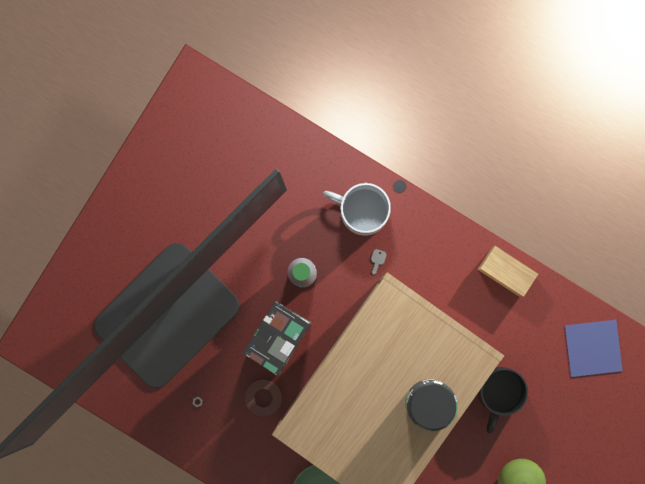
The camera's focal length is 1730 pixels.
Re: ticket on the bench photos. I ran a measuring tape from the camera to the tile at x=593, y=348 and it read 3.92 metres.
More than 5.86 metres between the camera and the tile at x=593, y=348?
No
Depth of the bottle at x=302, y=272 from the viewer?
3.79 metres
